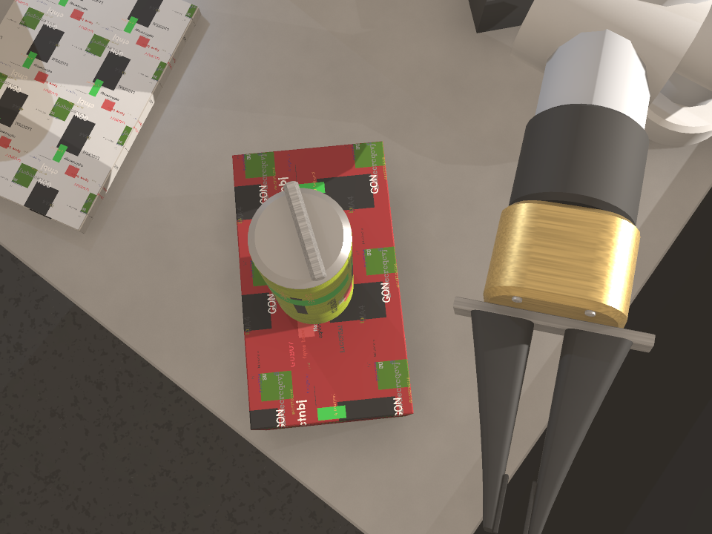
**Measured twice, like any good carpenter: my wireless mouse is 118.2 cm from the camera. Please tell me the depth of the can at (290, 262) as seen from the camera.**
37.6 cm

